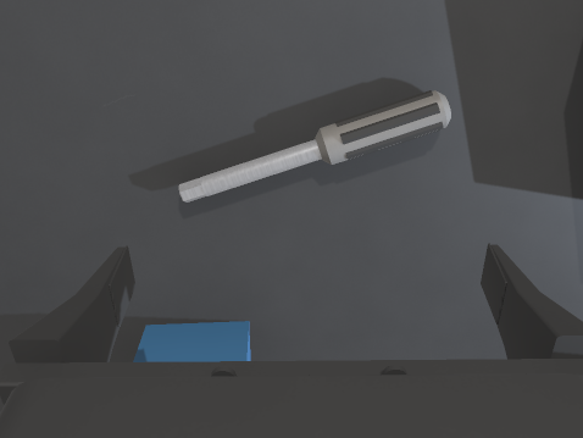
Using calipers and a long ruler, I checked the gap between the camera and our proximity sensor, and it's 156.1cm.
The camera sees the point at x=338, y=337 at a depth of 29.4cm.
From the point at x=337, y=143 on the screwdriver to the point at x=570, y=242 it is 12.9cm.
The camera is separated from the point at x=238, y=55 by 24.1cm.
